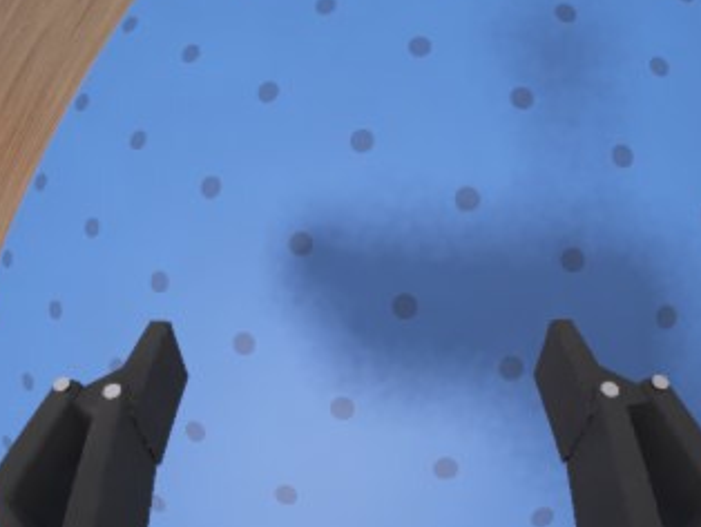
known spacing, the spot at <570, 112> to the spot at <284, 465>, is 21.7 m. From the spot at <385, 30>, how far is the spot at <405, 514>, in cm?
They're about 23.7 cm apart.
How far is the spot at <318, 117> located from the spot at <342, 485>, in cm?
Straight line: 17.7 cm.
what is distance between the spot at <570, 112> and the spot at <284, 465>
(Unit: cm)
About 21.7 cm, going by the photo. Is 21.7 m a typo?
